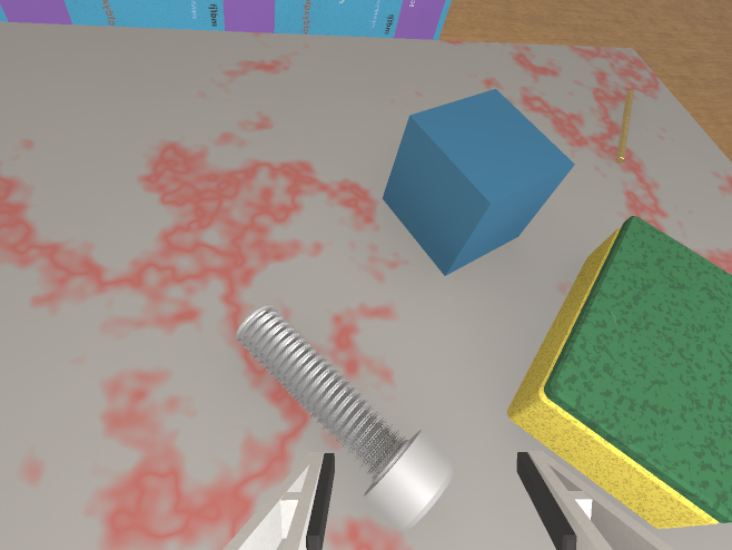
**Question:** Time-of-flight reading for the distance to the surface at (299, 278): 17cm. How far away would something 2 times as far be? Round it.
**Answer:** 34cm

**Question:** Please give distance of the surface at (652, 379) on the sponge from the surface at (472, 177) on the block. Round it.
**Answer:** 8cm

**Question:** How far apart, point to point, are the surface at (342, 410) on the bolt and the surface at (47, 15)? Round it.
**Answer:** 55cm

